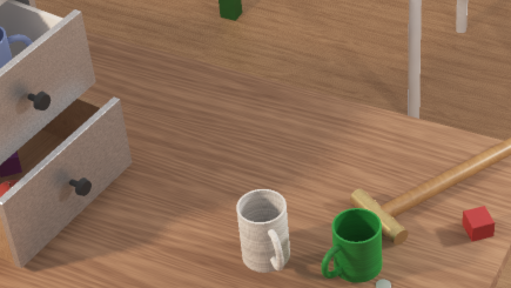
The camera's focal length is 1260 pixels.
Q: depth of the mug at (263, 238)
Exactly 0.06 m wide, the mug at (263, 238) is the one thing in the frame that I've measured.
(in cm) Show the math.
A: Actual span ~ 6.0 cm (given)
Edge pixels: (240, 233), (286, 228)
Span in pixels = sqrt((286 - 240)**2 + (233 - 228)**2) = 46 px
Depth = focal length * actual span / span in pixels = 1260 * 6.0 / 46 = 164.3 cm
